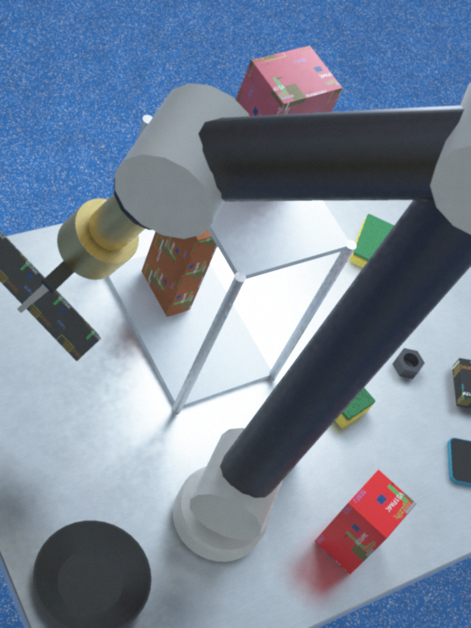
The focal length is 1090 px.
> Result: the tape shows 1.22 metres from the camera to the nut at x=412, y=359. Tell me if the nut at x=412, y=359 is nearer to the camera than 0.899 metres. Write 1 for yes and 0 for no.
0
